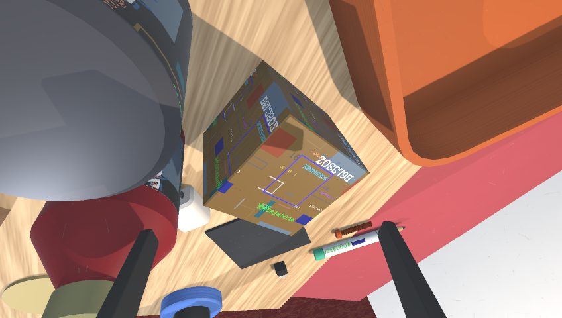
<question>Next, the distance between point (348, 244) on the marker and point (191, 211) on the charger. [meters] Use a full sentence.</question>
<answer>Between point (348, 244) on the marker and point (191, 211) on the charger, the distance is 0.245 meters.</answer>
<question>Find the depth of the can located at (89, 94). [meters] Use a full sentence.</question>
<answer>The z-distance from the camera to the can located at (89, 94) is 0.061 meters.</answer>
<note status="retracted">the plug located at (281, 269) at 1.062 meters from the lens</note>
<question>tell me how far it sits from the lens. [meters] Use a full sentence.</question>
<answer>The plug located at (281, 269) has a depth from the camera of 0.377 meters.</answer>
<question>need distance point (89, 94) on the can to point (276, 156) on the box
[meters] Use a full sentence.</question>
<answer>Point (89, 94) on the can and point (276, 156) on the box are 0.094 meters apart.</answer>
